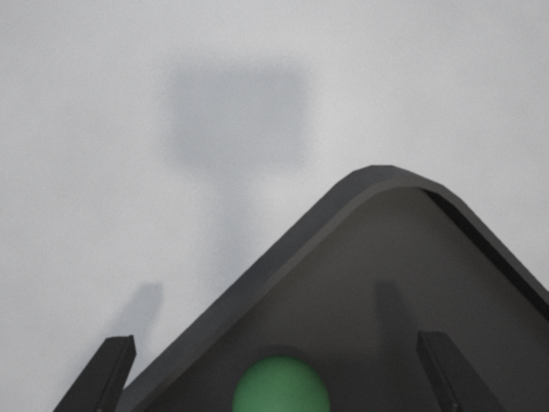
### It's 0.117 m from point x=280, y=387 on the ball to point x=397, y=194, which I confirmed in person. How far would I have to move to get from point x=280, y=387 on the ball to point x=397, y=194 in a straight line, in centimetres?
11.7cm

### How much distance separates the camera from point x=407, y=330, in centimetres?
About 25.8cm

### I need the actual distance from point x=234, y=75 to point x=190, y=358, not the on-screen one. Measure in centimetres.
About 14.4cm

